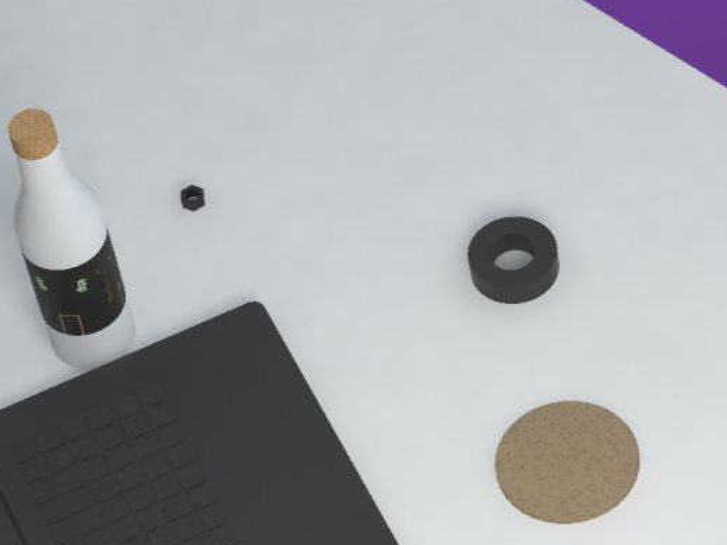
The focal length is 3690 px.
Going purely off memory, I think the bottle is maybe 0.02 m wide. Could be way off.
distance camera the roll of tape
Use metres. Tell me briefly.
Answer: Looks like 2.6 m.
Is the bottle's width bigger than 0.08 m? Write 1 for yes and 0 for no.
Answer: 0
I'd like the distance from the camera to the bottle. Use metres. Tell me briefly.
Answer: The bottle sits about 2.47 m away.
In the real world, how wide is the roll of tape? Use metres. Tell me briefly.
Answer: Around 0.06 m across.
